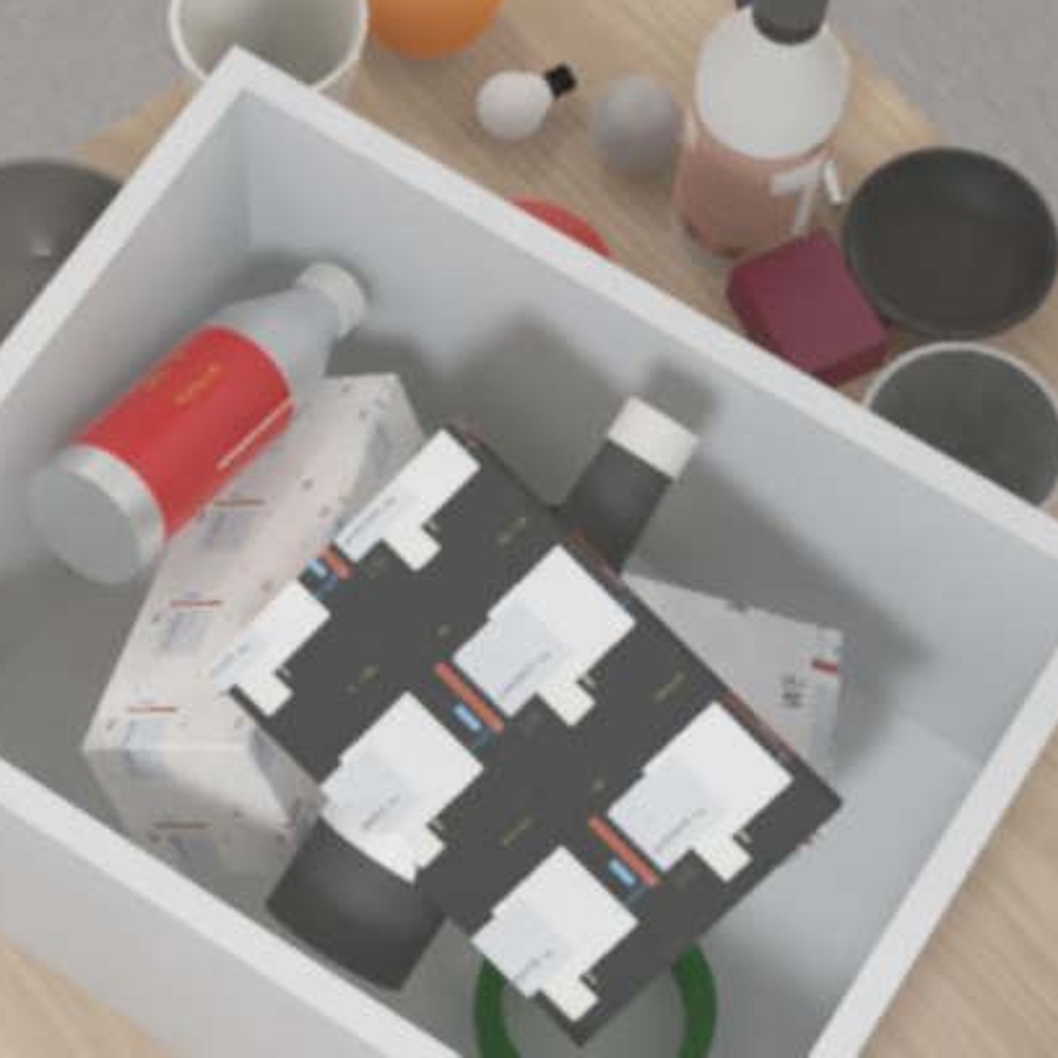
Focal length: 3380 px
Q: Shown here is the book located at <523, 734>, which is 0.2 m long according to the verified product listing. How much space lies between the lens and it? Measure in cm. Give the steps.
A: Real span = 20.0 cm (from the question)
Edges: (330, 543), (710, 923)
Span in the image = sqrt((710 - 330)^2 + (923 - 543)^2) = 537 px
Depth = focal length * real span / span in the image = 3380 * 20.0 / 537 = 125.9 cm
